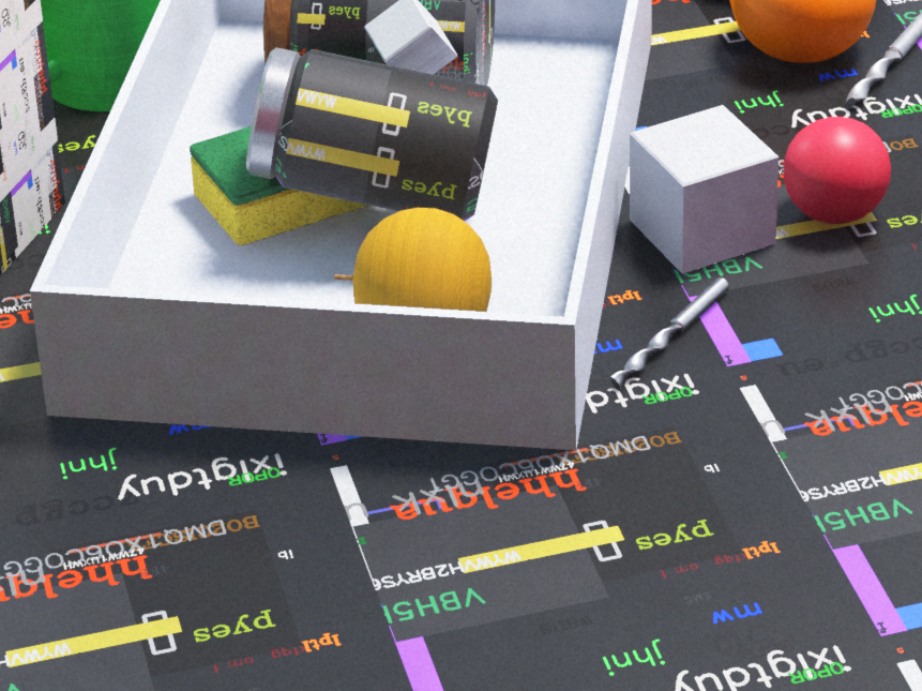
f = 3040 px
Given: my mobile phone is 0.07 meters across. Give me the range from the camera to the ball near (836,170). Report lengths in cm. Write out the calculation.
True span ≈ 5.6 cm
Edge pixels: (783, 170), (890, 170)
Span in pixels = 890 − 783 = 107 px
Distance from the camera = focal length × true span ÷ span in pixels = 3040 × 5.6 ÷ 107 = 159.1 cm
